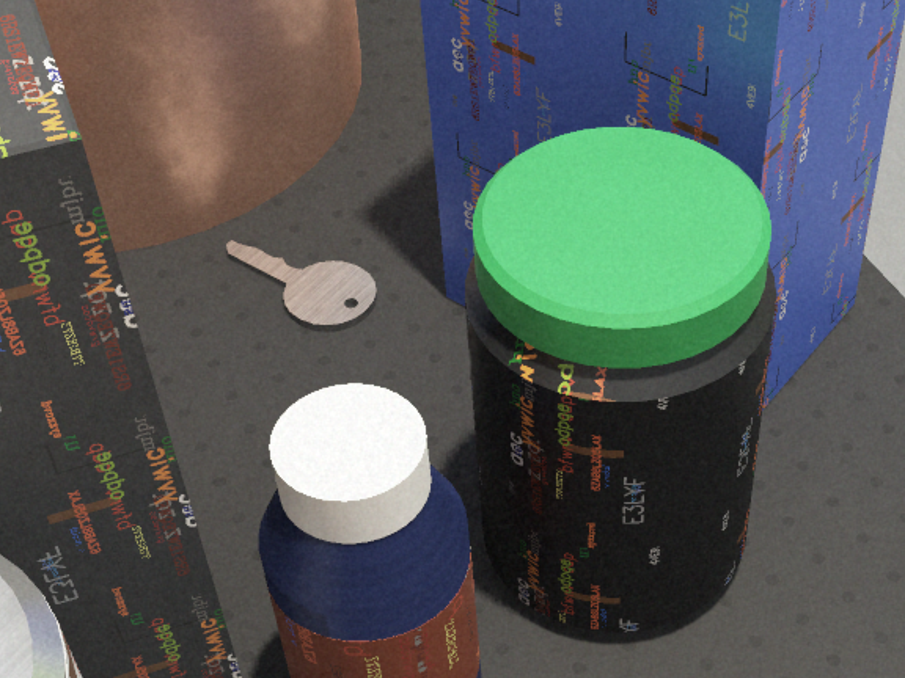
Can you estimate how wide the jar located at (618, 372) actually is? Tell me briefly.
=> The jar located at (618, 372) has a width of 2.4 in.
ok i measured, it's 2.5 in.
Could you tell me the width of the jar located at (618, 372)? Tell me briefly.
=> The jar located at (618, 372) has a width of 2.5 in.
